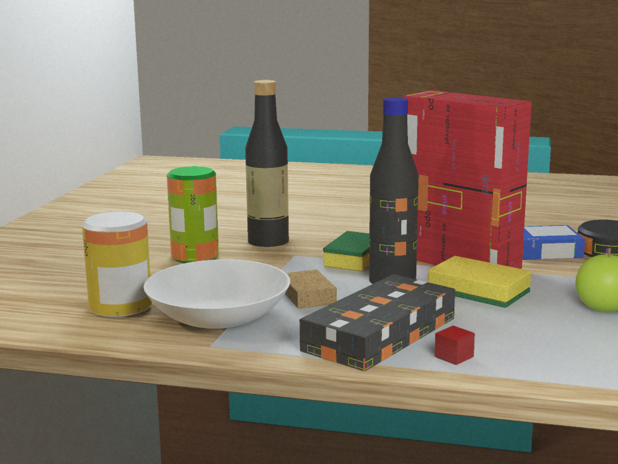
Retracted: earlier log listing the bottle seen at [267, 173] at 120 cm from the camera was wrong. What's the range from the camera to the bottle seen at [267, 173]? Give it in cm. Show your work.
Real size ≈ 23.4 cm
Opposite edges: (265, 80), (268, 246)
Apparent size = √((268 - 265)² + (246 - 80)²) = 166 px
Focal length ≈ 950 px
Distance from the camera = focal length × real size / apparent size = 950 × 23.4 / 166 = 133.9 cm
